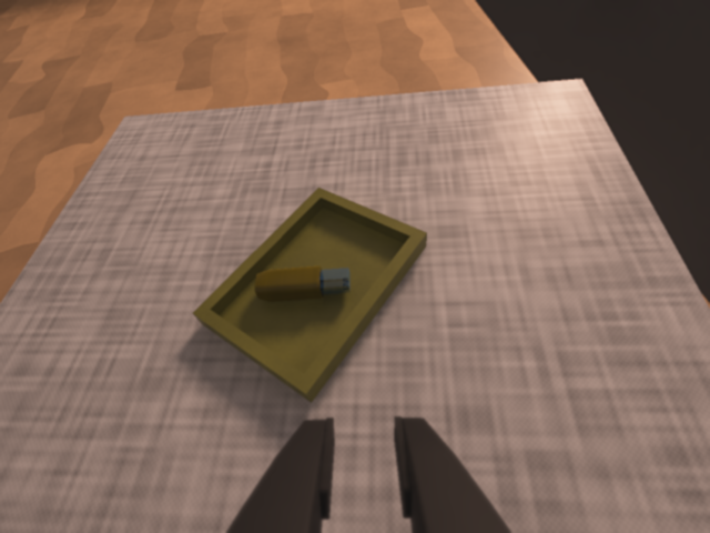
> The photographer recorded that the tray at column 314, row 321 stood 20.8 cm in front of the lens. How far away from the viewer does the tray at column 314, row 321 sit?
20.8 cm
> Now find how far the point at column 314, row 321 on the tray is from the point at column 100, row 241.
16.7 cm
